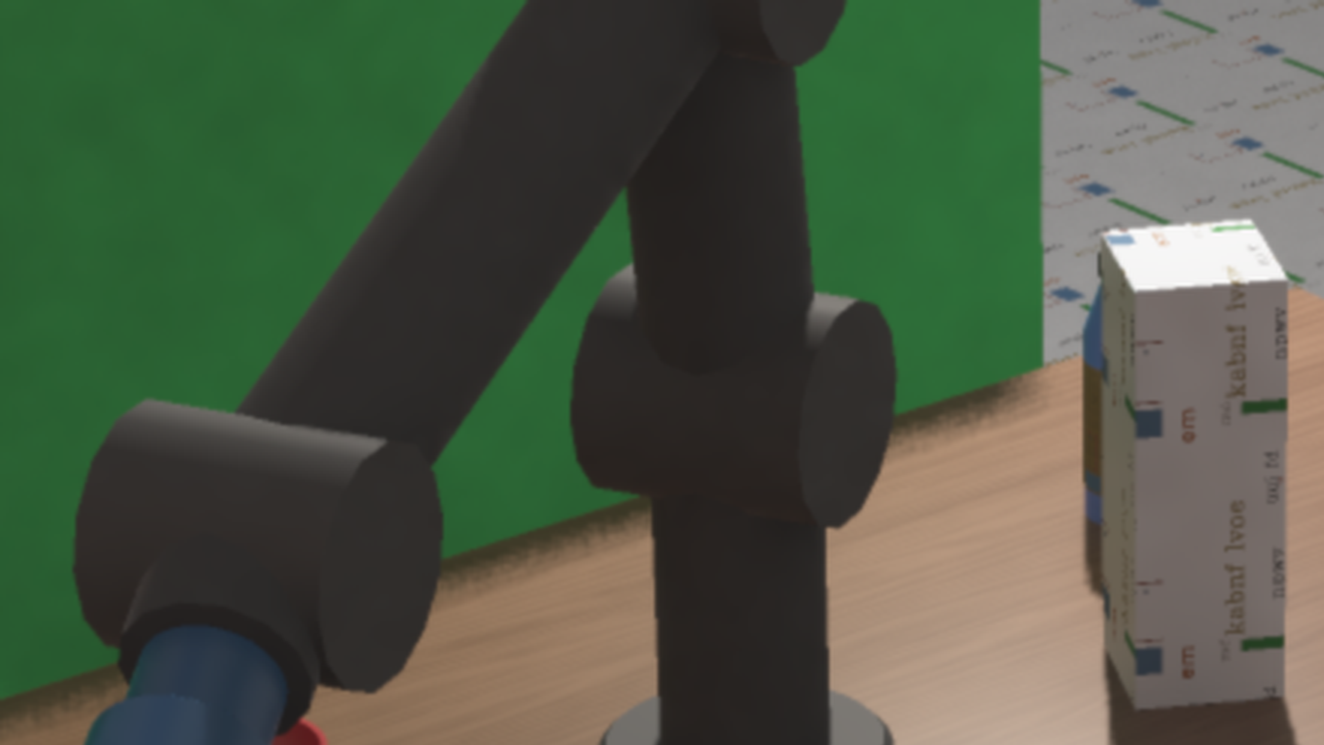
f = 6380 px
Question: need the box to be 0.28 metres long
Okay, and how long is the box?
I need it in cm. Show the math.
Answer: Distance ≈ 290.9 cm
Opposite edges: (1194, 224), (1194, 704)
Apparent size = 704 - 224 = 480 px
True size = distance · apparent size / focal length = 290.9 · 480 / 6380 = 21.9 cm
